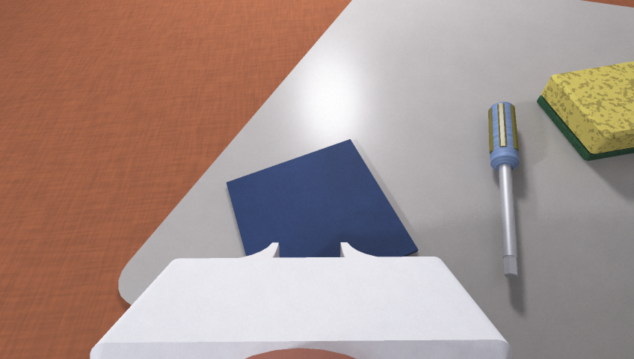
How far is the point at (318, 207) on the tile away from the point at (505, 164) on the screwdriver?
Around 11.7 centimetres

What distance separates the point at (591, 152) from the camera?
Around 20.4 centimetres

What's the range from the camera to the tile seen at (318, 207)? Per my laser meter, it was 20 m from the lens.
About 20.4 centimetres, going by the photo. Is 20 m a typo?

